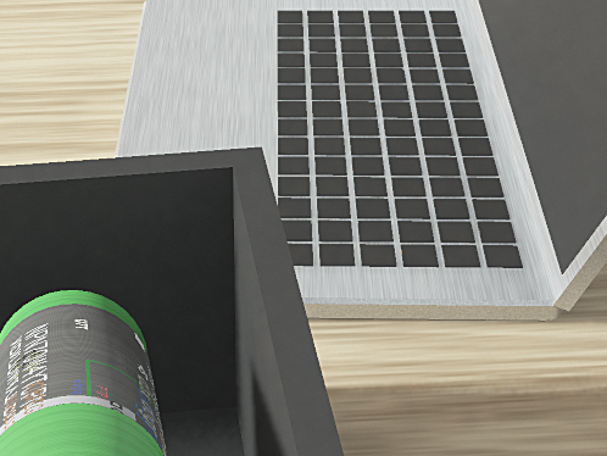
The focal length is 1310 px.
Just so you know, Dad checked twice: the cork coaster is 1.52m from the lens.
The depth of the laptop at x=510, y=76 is 0.72m.
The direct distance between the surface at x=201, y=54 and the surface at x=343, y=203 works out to 0.17m.
